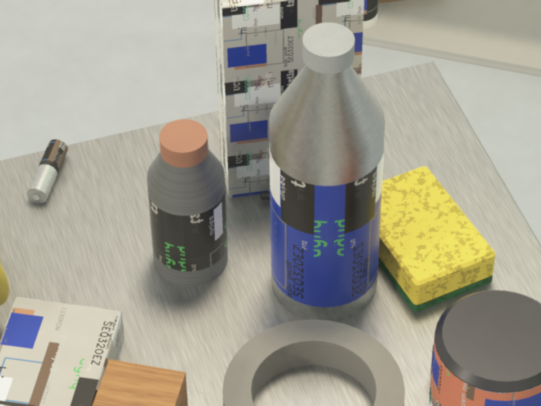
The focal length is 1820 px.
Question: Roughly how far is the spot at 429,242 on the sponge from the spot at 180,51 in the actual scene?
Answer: ~1.647 m

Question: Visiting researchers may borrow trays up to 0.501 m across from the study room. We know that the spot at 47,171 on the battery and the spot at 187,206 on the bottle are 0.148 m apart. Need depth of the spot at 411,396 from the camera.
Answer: It's 1.107 m away.

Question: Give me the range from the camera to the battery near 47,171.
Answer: The depth is 1.224 m.

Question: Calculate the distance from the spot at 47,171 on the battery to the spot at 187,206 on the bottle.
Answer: 0.148 m

